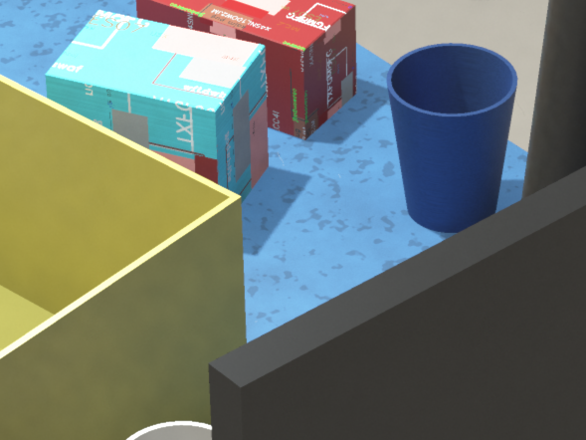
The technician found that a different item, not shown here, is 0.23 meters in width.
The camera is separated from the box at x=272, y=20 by 2.55 meters.
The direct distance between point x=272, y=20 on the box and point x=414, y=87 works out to 0.13 meters.
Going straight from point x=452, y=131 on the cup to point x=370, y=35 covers 1.98 meters.
